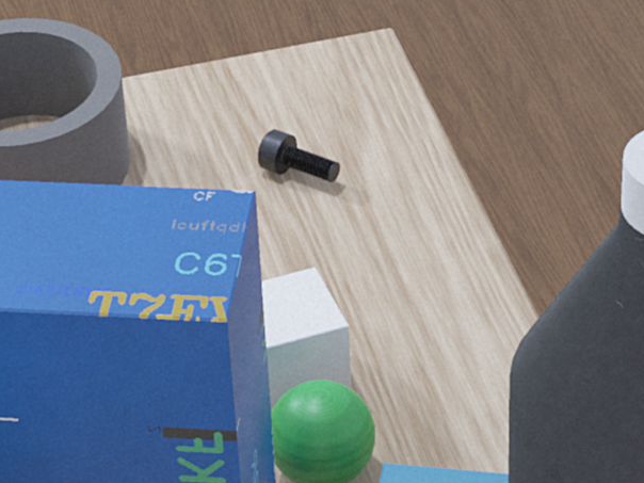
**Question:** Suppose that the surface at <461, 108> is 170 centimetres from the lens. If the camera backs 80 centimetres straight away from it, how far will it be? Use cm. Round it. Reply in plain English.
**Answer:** It works out to 250 centimetres.

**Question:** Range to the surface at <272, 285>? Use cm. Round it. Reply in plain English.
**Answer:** The distance from the camera to the surface at <272, 285> is 77 centimetres.

